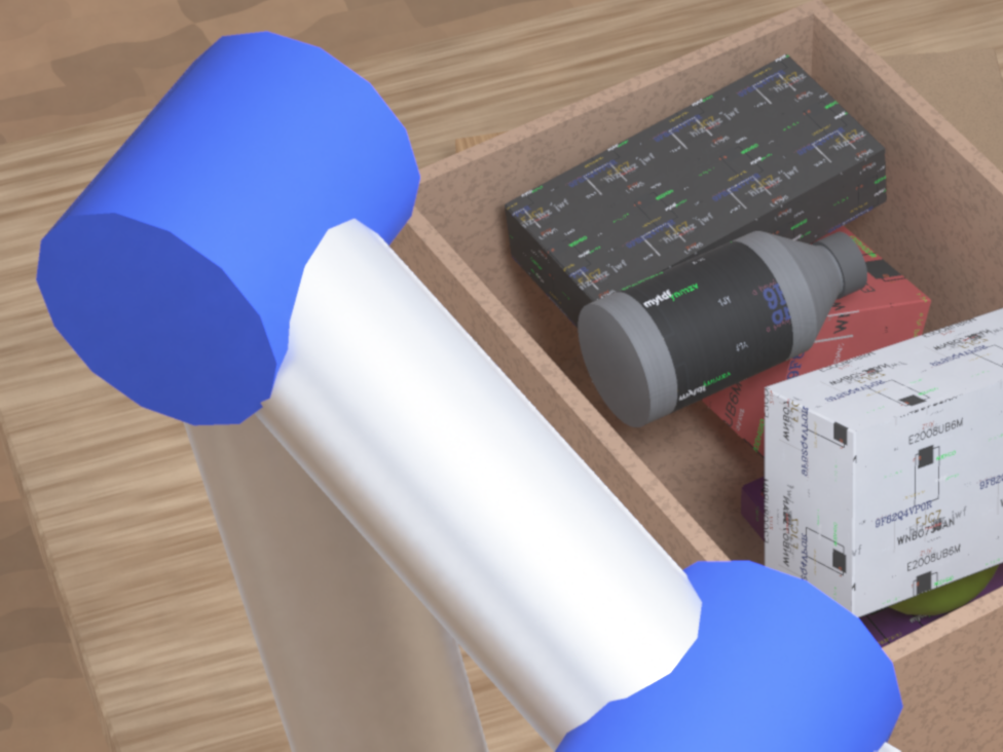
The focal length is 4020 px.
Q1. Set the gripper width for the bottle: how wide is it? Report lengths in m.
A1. 0.06 meters.

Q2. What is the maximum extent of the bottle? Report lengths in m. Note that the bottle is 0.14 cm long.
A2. About 0.14 meters, going by the photo. Is 0.14 cm a typo?

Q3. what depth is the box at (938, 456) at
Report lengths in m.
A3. 1.79 meters.

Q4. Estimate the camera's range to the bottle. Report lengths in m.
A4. 1.88 meters.

